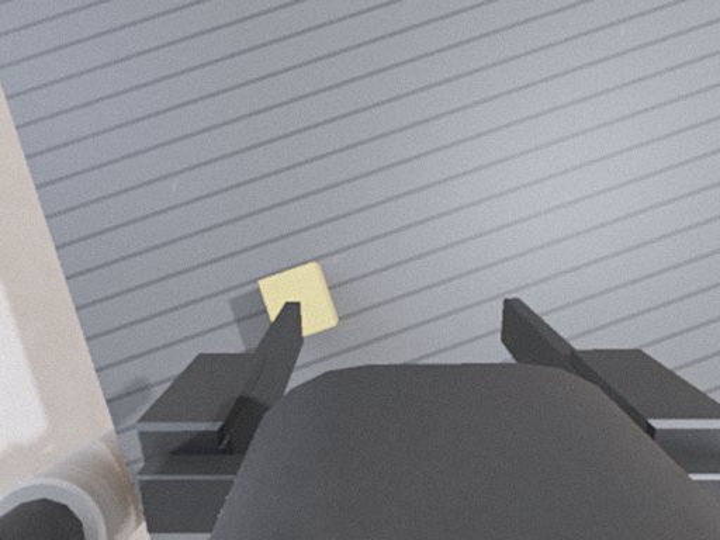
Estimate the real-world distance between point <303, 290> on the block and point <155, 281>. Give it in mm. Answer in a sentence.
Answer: The segment joining point <303, 290> on the block and point <155, 281> has a length of 130 mm.
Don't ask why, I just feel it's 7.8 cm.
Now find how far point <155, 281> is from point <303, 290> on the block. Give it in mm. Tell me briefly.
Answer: Straight-line distance, point <303, 290> on the block to point <155, 281>: 130 mm.
